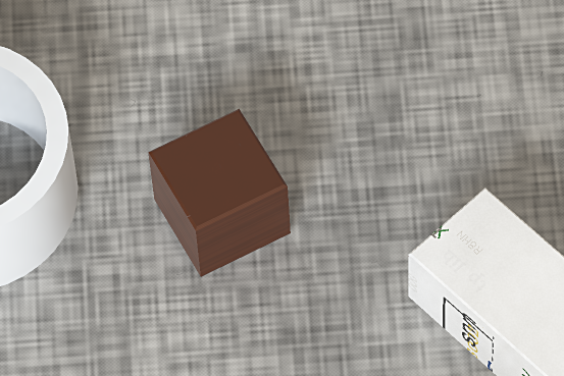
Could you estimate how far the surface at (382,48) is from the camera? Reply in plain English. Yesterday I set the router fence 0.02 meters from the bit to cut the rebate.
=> Roughly 1.52 meters.
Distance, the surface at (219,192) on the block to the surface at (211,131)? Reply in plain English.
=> About 0.03 meters, straight-line.
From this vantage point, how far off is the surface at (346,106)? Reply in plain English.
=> Around 1.51 meters.
